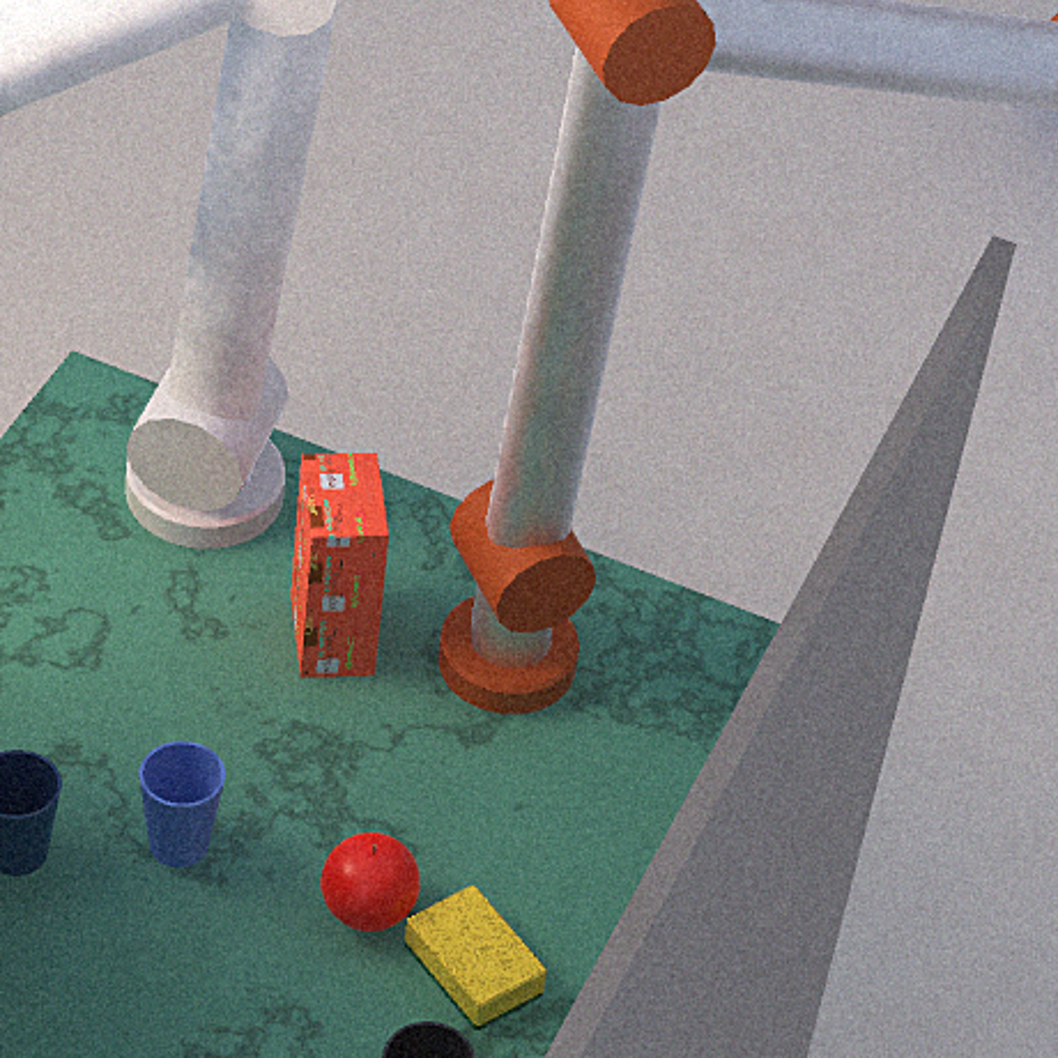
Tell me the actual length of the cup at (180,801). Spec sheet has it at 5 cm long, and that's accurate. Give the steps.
True size = 5.0 cm (as stated)
So the length is 5.0 cm.
